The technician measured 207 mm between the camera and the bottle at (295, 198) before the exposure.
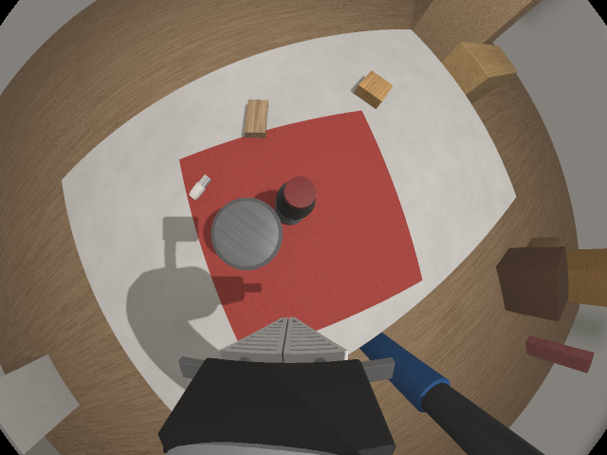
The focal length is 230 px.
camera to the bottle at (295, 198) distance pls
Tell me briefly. The bottle at (295, 198) sits 207 mm from the camera.
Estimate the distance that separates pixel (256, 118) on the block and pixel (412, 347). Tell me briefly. As the crow flies, pixel (256, 118) on the block to pixel (412, 347) is 1581 mm.
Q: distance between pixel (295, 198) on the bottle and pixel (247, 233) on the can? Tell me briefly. Straight-line distance, pixel (295, 198) on the bottle to pixel (247, 233) on the can: 54 mm.
